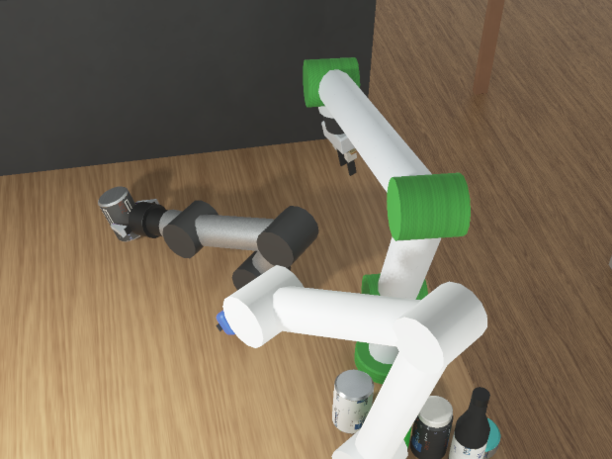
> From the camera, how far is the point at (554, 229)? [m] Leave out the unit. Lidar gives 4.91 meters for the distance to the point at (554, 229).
4.91
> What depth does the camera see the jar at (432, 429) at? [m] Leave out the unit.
2.23
